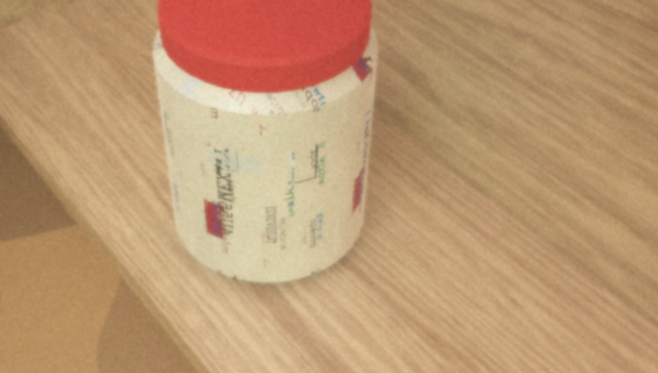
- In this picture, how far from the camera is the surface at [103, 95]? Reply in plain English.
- The camera sees the surface at [103, 95] at a depth of 459 millimetres.
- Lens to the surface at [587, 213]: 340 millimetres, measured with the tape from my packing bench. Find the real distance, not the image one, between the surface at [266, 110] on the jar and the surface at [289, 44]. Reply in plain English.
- The straight-line distance between the surface at [266, 110] on the jar and the surface at [289, 44] is 23 millimetres.
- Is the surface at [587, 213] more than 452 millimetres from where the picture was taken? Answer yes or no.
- No
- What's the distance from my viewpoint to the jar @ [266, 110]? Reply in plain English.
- The camera depth at the jar @ [266, 110] is 280 millimetres.
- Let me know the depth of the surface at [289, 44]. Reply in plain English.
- Along the camera's viewing axis, the surface at [289, 44] is 276 millimetres out.
